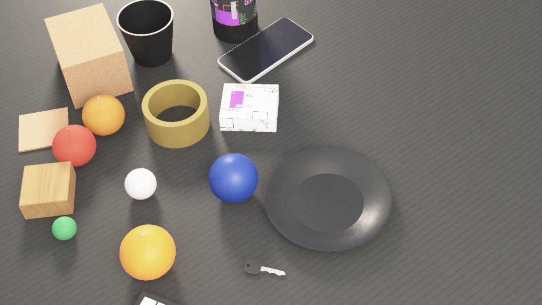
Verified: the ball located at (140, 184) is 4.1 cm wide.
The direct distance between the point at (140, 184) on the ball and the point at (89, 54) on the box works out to 22.3 cm.
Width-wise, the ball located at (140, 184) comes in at 4.1 cm.
